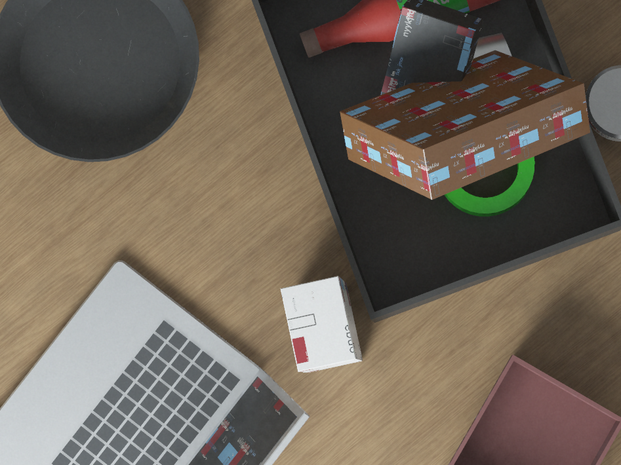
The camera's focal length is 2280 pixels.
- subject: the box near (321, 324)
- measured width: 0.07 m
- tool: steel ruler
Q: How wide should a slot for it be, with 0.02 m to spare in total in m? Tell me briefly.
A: That would be 0.09 m.
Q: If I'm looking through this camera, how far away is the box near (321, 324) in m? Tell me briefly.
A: The box near (321, 324) sits 2.48 m from the camera.
